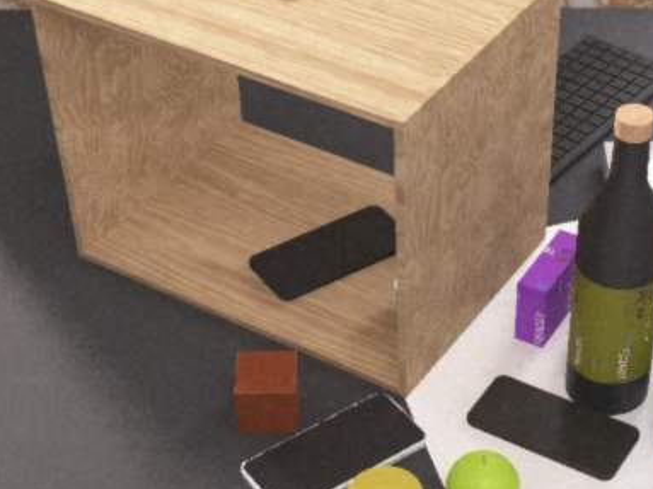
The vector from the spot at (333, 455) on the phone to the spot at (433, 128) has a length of 1 foot.
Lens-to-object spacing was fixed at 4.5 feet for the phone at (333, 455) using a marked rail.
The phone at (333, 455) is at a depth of 4.5 feet.
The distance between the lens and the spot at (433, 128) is 4.2 feet.
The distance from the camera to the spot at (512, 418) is 4.6 feet.
